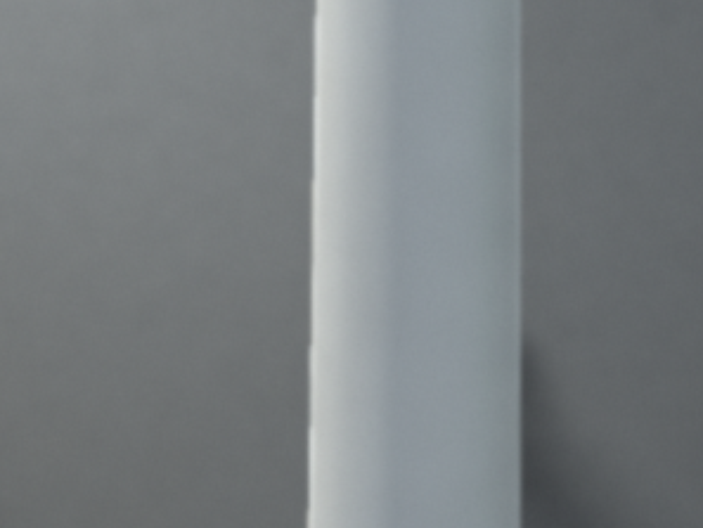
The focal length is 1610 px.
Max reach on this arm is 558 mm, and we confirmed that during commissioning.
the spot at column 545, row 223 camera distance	788 mm
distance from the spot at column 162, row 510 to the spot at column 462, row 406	453 mm
